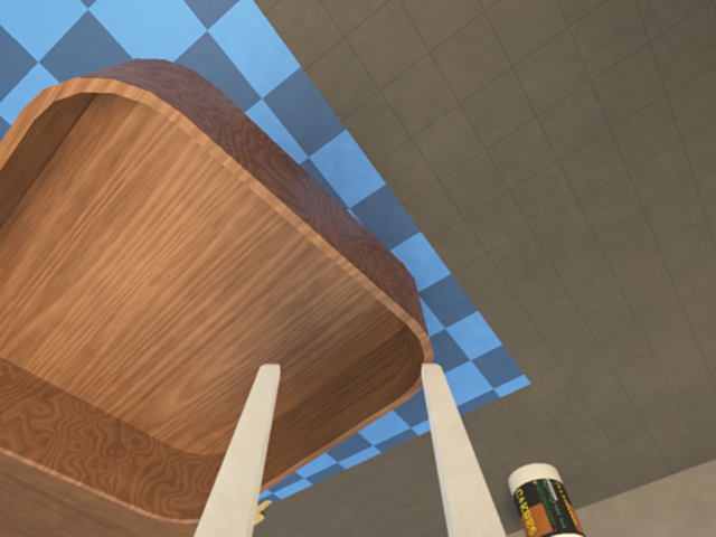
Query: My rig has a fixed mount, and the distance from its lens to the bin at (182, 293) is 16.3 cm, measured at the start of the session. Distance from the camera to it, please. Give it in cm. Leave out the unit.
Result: 16.3
